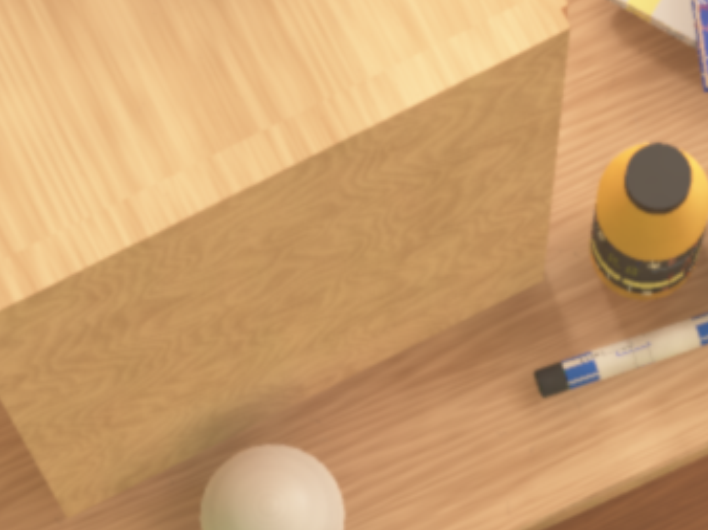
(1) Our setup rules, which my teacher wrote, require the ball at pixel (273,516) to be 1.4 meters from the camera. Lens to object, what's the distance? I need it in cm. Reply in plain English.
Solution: Close to 195 cm.
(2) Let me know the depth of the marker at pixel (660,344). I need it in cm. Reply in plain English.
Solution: 202 cm from the camera.
